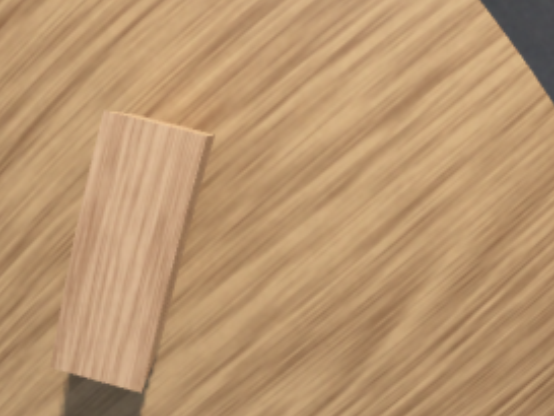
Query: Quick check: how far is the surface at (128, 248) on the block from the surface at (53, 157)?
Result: 11.2 cm.
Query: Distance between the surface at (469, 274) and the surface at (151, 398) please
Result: 23.5 cm.
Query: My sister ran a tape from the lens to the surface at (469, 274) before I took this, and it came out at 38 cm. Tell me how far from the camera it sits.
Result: 38 cm.
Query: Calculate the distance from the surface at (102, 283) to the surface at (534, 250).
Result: 28.4 cm.
